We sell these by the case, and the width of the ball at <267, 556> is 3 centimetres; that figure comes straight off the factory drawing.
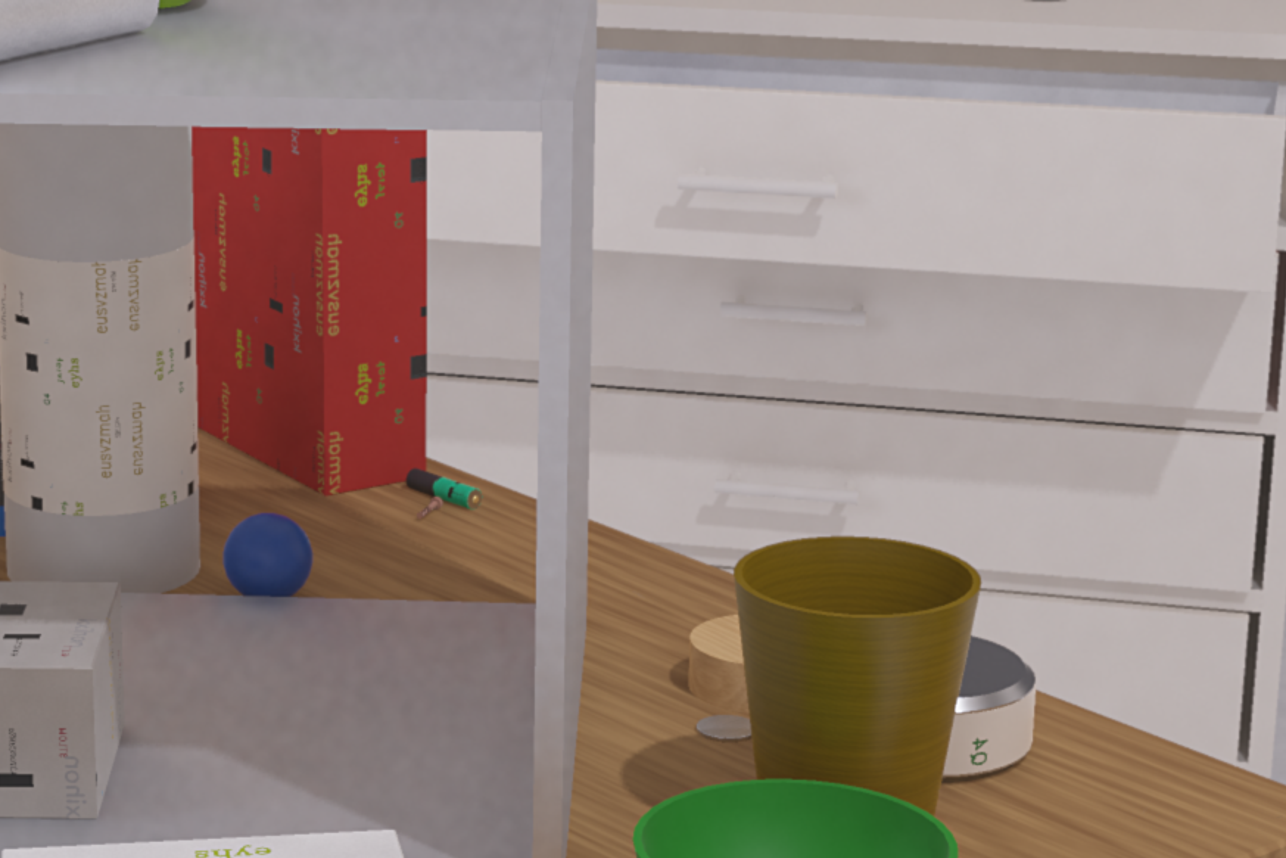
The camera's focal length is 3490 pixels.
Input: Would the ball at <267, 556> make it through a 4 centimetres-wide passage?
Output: Yes.
